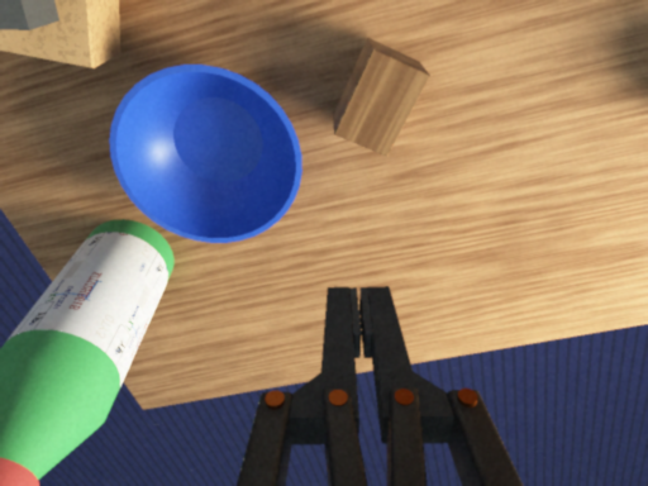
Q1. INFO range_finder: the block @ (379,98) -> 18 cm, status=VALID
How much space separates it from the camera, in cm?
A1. 18

